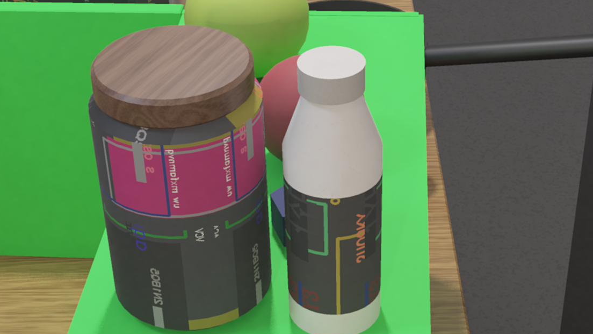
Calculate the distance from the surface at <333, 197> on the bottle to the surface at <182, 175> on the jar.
6.8 centimetres
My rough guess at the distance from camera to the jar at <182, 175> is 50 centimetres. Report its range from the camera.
51.5 centimetres
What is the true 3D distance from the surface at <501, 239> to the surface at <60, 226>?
126.1 centimetres
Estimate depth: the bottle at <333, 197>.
51.9 centimetres
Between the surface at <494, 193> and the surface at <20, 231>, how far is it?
137.9 centimetres
